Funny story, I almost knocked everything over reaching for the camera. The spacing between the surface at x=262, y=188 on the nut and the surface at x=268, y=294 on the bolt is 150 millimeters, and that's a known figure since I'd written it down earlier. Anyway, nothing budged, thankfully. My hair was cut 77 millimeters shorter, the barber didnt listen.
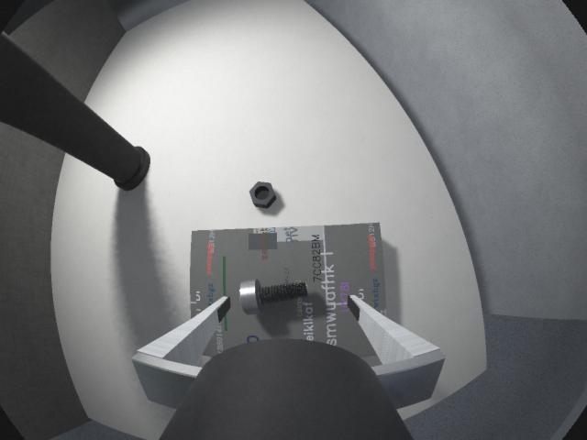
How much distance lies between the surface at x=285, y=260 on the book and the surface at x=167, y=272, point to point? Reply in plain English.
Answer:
It comes to 189 millimeters.
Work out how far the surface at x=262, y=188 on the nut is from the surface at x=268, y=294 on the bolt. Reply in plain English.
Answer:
150 millimeters, as you mentioned.
